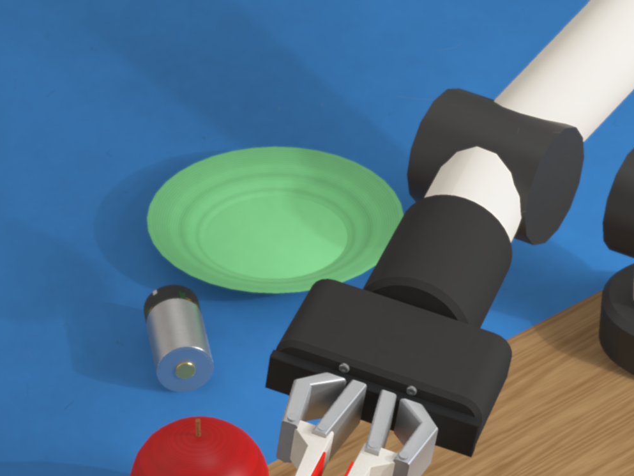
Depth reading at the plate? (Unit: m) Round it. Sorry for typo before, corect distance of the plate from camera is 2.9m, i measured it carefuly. 2.9
